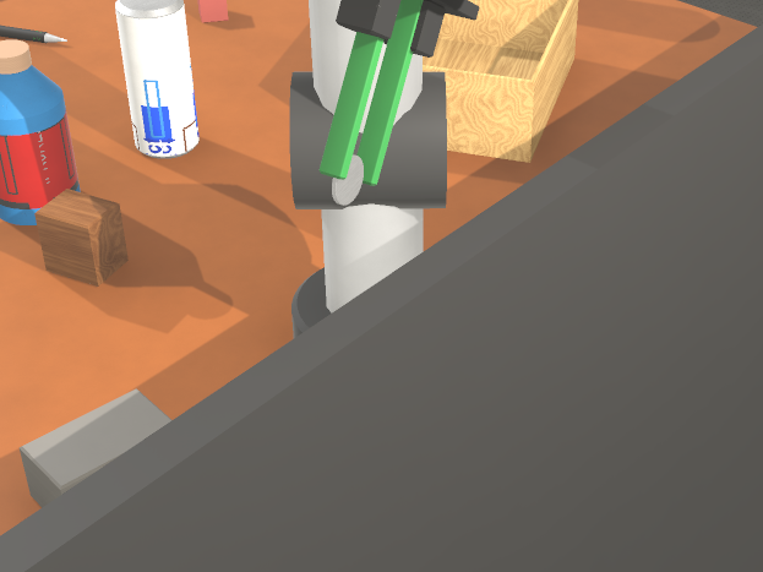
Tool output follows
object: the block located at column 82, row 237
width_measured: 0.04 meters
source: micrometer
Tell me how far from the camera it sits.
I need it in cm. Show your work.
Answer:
Physical size = 4.0 cm, as given
Edge pixels: (40, 244), (123, 231)
Size in the image = √((123 − 40)² + (244 − 231)²) = 84 px
Focal length ≈ 1350 px
Distance = focal length × physical size ÷ size in the image = 1350 × 4.0 ÷ 84 = 64.3 cm
